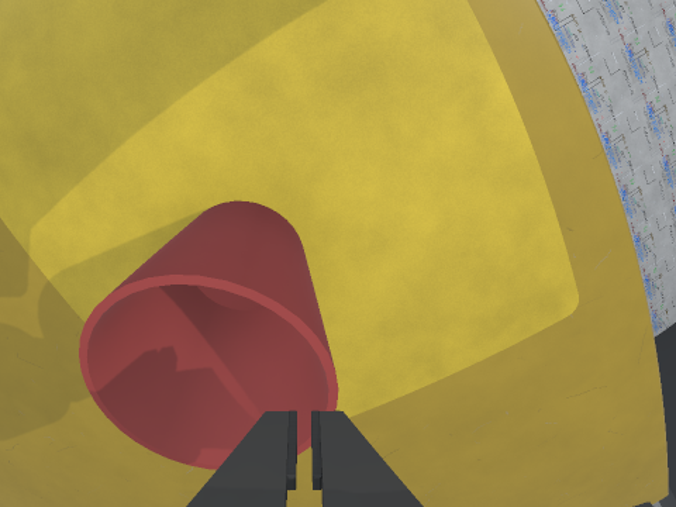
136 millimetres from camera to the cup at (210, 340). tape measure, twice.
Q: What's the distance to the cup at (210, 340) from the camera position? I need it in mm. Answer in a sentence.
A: Seen from the camera, the cup at (210, 340) lies at a depth of 136 millimetres.
